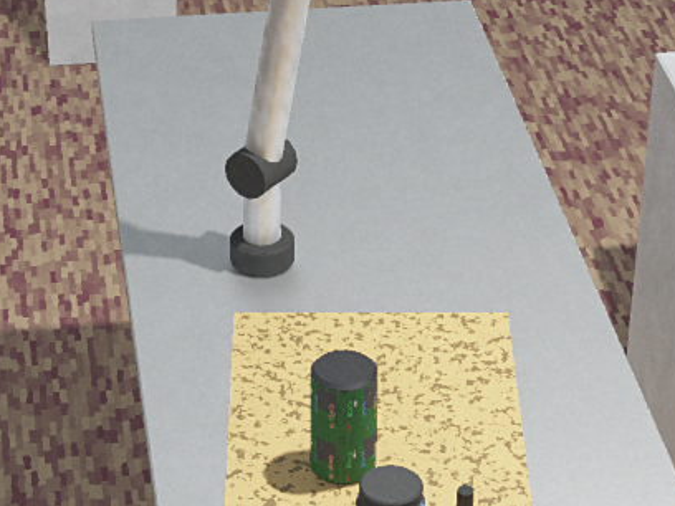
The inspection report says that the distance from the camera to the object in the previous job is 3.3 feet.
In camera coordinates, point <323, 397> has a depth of 7.2 feet.
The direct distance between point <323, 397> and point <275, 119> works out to 1.3 feet.
